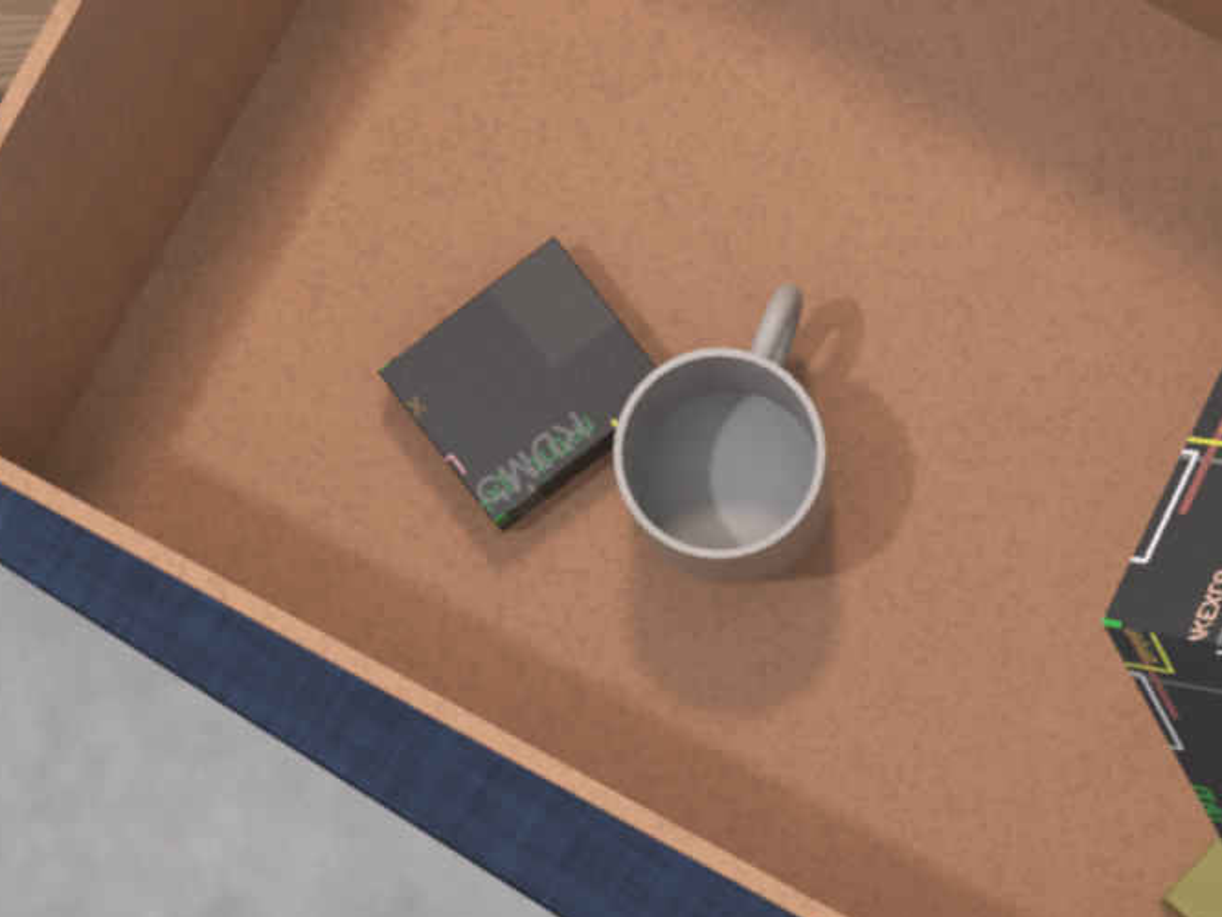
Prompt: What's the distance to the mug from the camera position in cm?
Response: 135 cm.

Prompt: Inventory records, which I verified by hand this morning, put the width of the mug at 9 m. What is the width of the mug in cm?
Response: That 9 m doesn't fit this picture. I'd estimate 9 cm.

